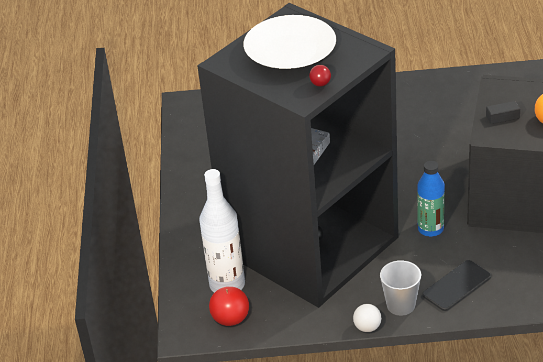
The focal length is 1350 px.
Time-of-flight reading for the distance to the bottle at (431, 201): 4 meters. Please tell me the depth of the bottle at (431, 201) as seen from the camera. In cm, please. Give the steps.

Depth ≈ 400.0 cm, as given
Answer: 400.0 cm
